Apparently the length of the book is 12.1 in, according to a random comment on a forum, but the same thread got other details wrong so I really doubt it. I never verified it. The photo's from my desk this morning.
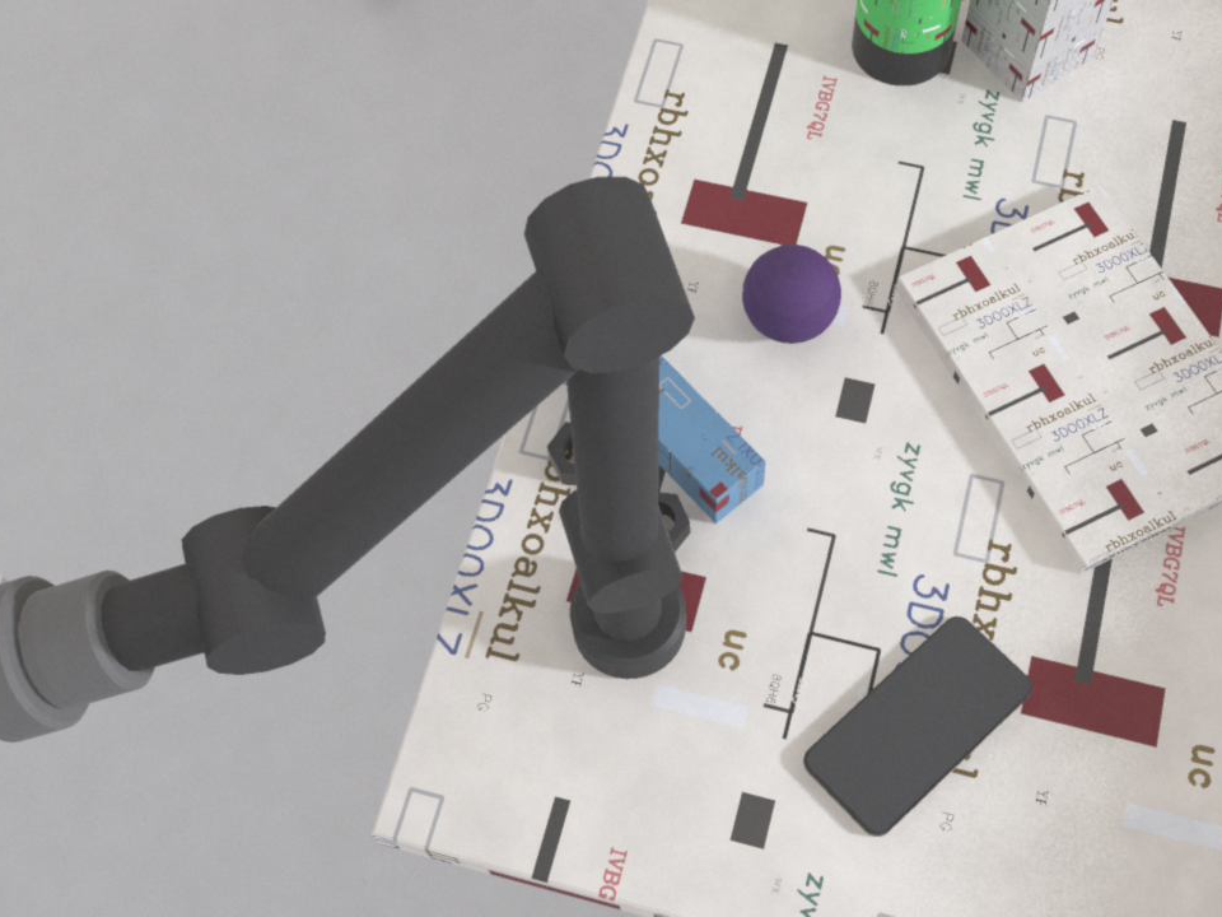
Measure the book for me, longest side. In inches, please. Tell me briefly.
Around 9.7 in, longest side.
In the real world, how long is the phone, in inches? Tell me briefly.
Around 5.8 in long.
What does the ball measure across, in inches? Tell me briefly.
Somewhere near 2.6 in.
